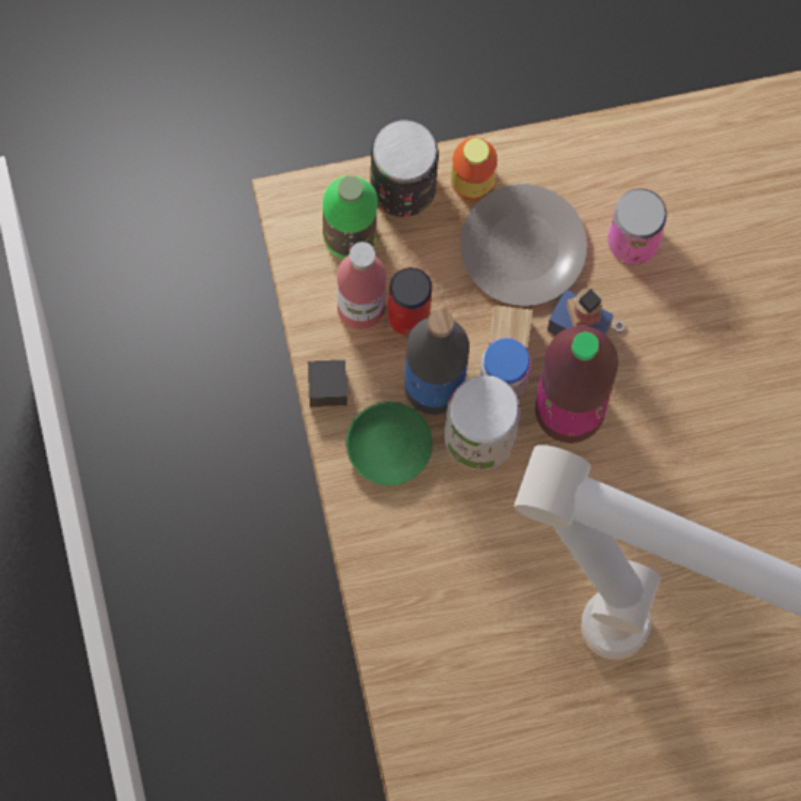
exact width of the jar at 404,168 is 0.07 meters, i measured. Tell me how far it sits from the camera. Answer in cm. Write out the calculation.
Actual size = 7.0 cm (given)
Opposite edges: (371, 167), (437, 170)
Size in pixels = √((437 − 371)² + (170 − 167)²) = 66 px
Focal length ≈ 4040 px
Distance = focal length × actual size / size in pixels = 4040 × 7.0 / 66 = 428.5 cm
